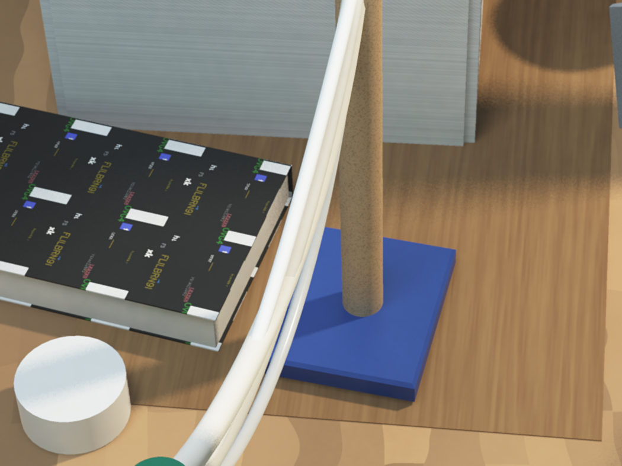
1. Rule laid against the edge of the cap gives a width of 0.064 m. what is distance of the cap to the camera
approximately 1.162 m
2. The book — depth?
approximately 1.26 m
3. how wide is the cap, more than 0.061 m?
yes
